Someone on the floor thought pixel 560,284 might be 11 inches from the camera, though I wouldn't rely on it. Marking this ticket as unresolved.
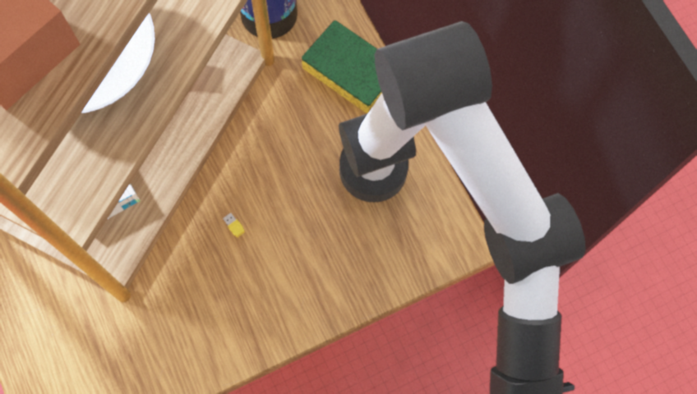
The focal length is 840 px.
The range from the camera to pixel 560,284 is 68 inches.
